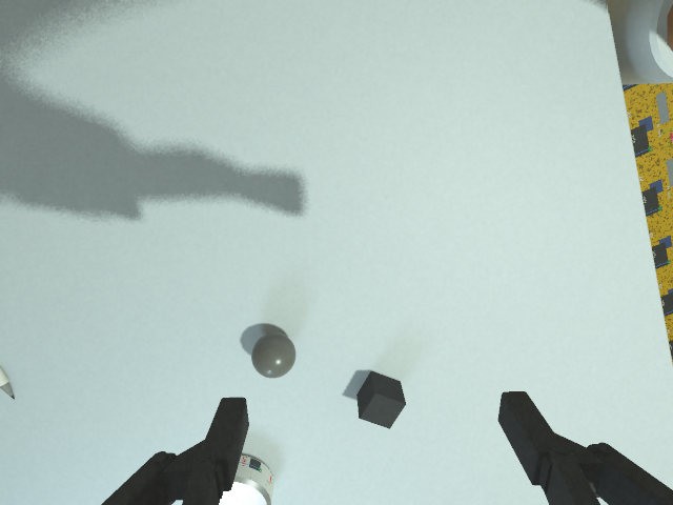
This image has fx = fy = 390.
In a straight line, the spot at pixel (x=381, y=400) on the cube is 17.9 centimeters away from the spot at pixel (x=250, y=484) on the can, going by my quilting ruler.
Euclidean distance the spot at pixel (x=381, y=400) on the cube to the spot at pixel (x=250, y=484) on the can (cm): 17.9
